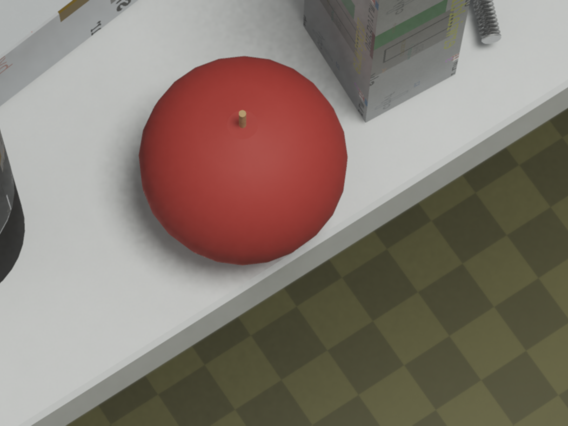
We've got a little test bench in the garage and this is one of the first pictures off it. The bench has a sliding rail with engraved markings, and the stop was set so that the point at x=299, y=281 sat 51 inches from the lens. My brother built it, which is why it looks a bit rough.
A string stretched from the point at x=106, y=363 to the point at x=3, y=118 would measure 4 inches.
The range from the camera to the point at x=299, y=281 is 51 inches.
